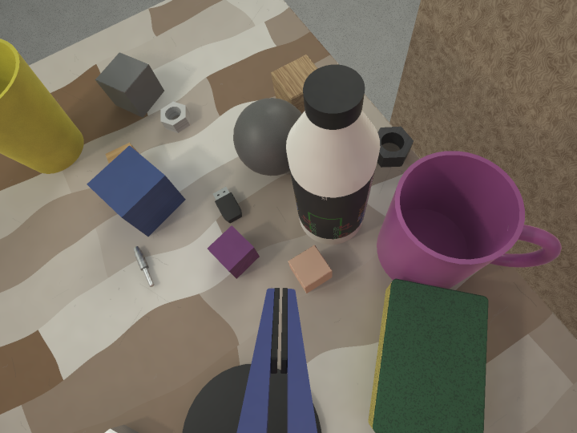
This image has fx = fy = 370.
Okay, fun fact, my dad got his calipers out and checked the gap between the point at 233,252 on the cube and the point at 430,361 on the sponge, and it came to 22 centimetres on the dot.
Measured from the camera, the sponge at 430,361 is 33.3 centimetres away.
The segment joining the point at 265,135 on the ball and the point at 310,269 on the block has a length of 15 centimetres.
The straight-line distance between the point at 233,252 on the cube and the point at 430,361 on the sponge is 22 centimetres.
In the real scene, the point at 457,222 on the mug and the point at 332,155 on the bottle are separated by 21.9 centimetres, point to point.
